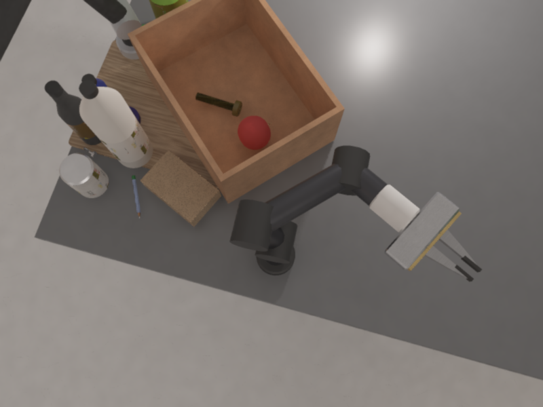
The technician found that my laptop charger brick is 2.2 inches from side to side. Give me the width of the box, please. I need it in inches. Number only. 3.9
